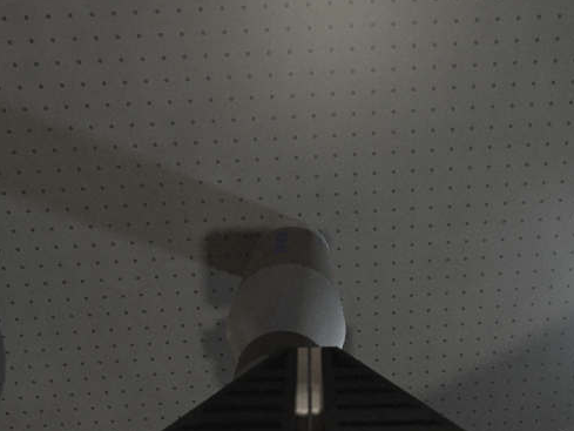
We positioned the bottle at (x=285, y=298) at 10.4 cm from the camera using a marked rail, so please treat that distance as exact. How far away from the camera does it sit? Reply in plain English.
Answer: Depth: 10.4 cm.
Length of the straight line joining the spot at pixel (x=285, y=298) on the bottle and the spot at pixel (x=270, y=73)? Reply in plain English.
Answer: It comes to 10.2 cm.
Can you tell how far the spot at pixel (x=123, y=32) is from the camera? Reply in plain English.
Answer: That's 16.6 cm.
